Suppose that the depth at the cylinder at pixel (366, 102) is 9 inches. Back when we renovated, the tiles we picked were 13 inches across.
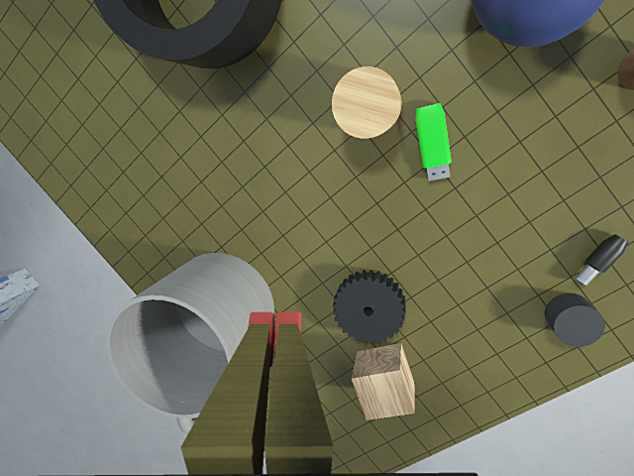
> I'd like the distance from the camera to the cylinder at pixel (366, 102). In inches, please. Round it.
It's 9 inches.
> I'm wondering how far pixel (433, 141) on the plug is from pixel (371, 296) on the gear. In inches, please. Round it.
4 inches
